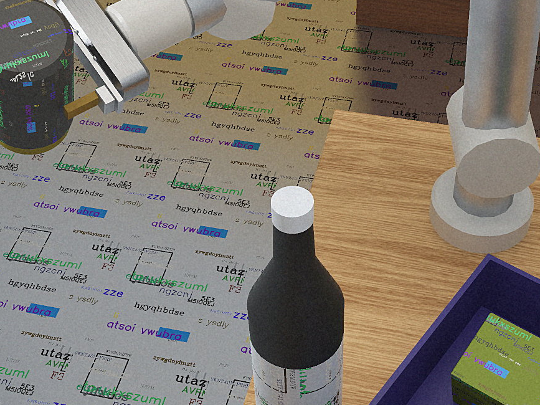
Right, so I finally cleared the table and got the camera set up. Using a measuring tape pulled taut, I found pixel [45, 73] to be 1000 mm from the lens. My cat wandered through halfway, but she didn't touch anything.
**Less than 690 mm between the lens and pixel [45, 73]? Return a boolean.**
False

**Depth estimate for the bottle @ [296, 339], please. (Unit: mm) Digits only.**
878

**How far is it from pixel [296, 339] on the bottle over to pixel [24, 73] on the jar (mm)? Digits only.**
377

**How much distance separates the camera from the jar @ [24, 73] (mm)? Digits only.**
992

